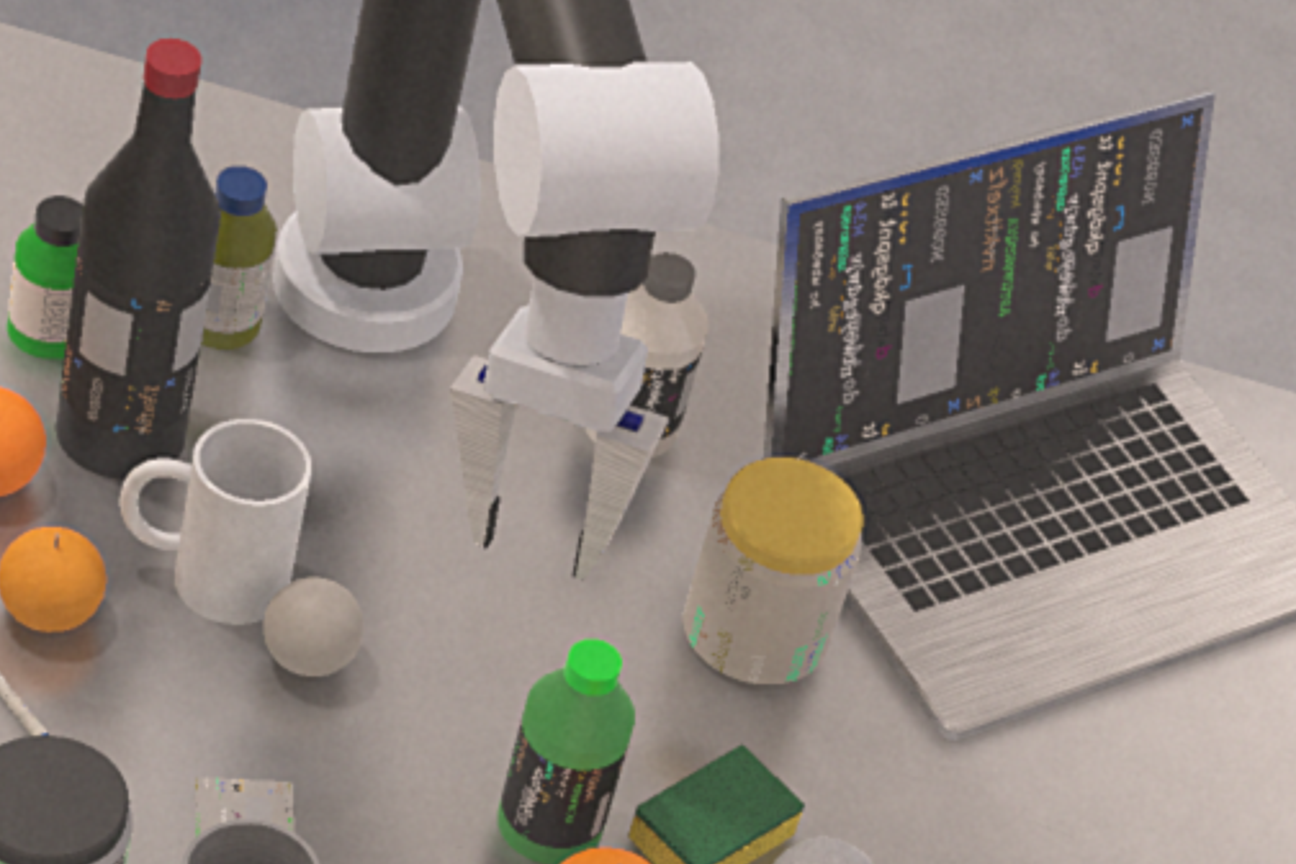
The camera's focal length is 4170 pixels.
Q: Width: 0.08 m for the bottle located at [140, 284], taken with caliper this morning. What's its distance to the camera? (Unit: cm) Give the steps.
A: Actual size: about 8.0 cm (as stated)
Opposite edges: (77, 249), (212, 267)
Apparent size = sqrt((212 - 77)^2 + (267 - 249)^2) = 136 px
Distance from the camera = focal length * actual size / apparent size = 4170 * 8.0 / 136 = 245.3 cm
